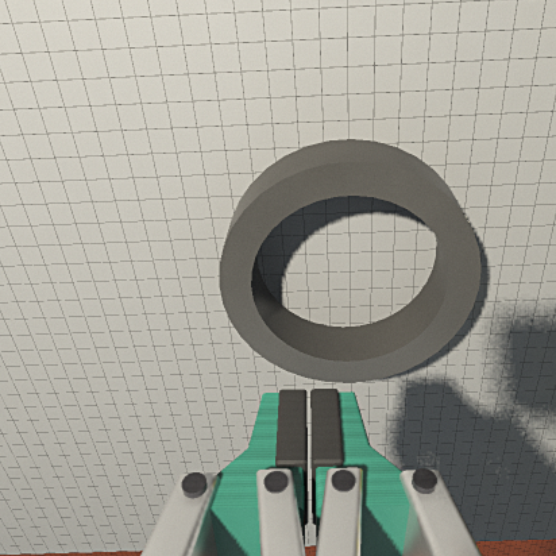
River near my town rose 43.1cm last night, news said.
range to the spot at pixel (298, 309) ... 24.3cm
